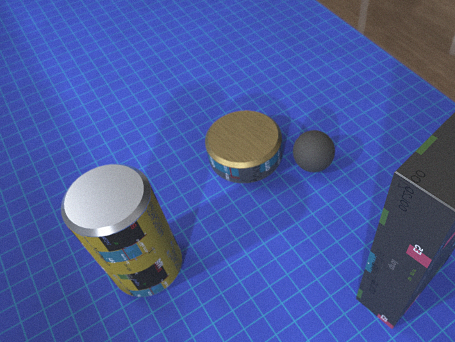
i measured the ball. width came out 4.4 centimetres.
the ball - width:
4.4 centimetres
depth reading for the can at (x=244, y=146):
46 centimetres
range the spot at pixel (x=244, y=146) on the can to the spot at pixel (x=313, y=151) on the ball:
7.5 centimetres
